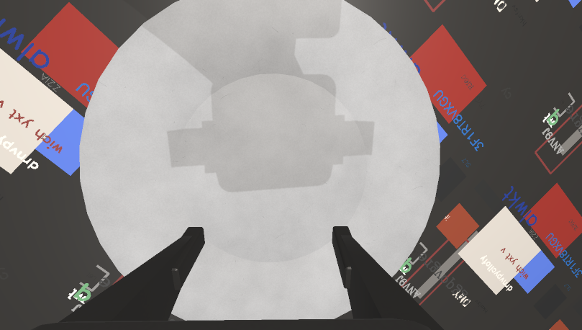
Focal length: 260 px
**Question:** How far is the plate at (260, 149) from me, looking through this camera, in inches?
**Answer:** about 7.3 inches

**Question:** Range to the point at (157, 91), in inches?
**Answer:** about 6.4 inches

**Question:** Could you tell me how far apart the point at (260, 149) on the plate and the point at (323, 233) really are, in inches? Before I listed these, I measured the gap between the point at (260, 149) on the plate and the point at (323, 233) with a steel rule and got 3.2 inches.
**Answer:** 3.2 inches

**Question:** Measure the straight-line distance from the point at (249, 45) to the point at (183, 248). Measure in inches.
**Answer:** about 5.1 inches

